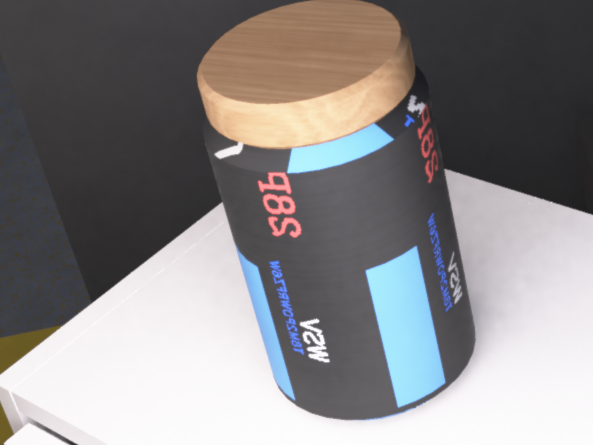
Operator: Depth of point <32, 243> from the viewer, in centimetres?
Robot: 289.7 cm.
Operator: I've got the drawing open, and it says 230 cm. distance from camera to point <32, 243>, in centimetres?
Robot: 230 cm.
